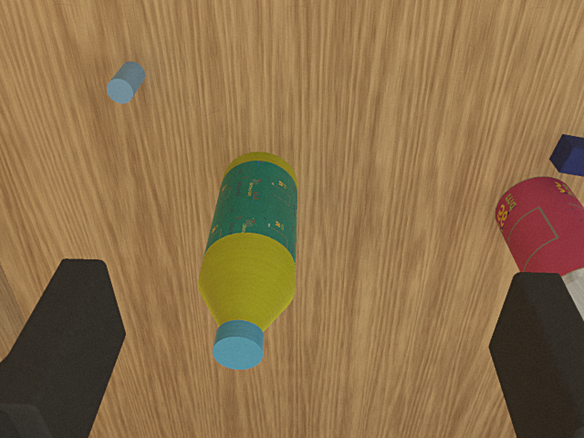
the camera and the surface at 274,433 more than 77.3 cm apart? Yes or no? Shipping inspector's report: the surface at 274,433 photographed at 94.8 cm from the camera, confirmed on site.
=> yes
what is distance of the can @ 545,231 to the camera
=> 54.7 cm.
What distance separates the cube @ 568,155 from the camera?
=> The depth is 56.9 cm.
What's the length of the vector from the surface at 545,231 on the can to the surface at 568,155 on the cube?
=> I get 9.1 cm.
